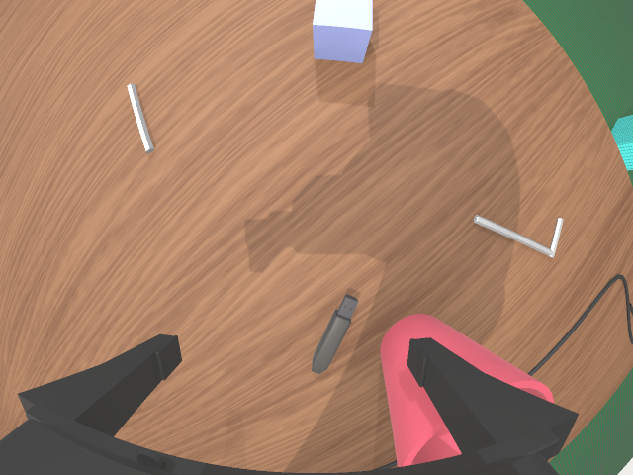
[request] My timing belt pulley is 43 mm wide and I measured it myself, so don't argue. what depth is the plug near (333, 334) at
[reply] 158 mm
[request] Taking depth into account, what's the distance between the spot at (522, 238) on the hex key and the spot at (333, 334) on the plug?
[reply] 143 mm
